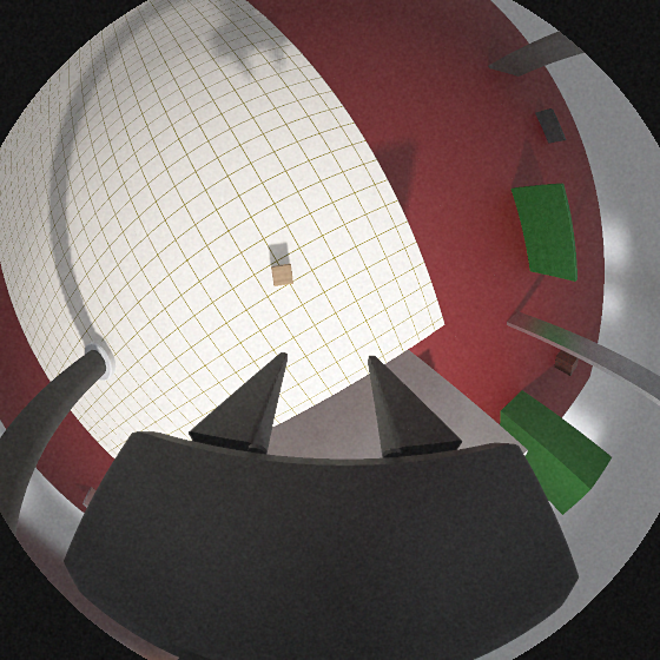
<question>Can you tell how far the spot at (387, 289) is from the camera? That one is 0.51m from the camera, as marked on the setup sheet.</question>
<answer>0.51m</answer>
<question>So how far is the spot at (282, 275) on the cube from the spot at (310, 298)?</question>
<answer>0.087m</answer>
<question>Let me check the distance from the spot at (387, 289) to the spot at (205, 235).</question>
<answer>0.404m</answer>
